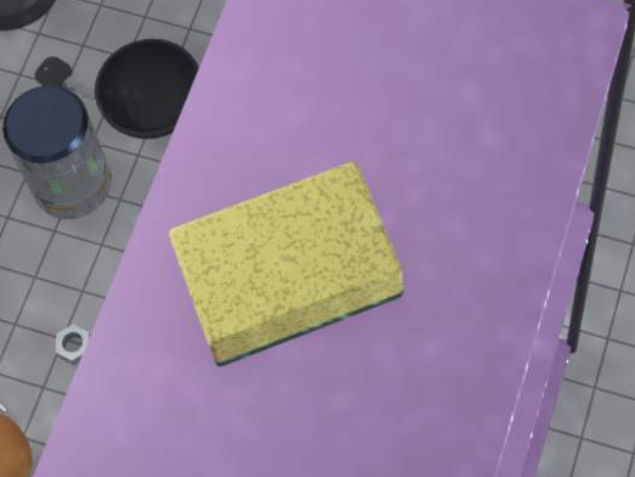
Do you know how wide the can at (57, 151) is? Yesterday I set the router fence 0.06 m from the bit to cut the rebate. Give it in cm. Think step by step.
Distance from the camera ≈ 145.9 cm
Edge pixels: (20, 171), (95, 133)
Span in the image = √((95 - 20)² + (171 - 133)²) = 84 px
Focal length ≈ 1880 px
Actual span = distance from the camera × span in the image / focal length = 145.9 × 84 / 1880 = 6.5 cm
